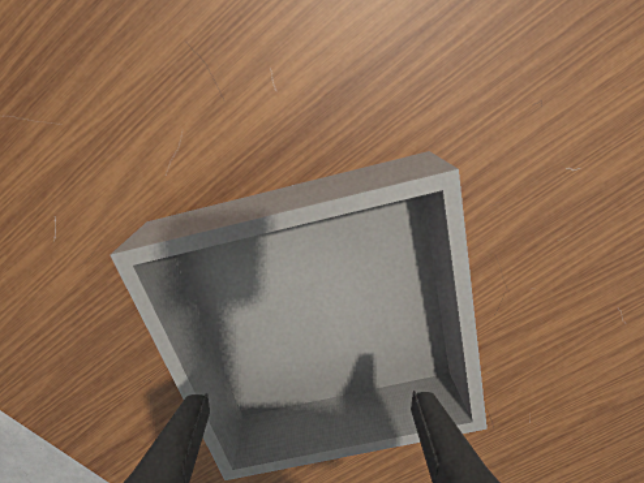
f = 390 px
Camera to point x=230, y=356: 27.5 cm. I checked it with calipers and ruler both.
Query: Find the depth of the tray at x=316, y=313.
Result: About 26.3 cm.
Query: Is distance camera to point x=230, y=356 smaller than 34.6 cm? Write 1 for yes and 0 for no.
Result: 1
